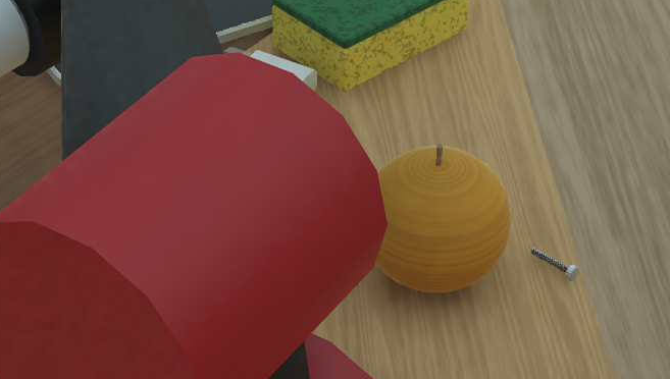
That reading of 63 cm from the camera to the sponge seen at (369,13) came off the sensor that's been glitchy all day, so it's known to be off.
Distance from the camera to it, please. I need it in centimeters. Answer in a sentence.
The distance between the lens and the sponge seen at (369,13) is 94.3 centimeters.
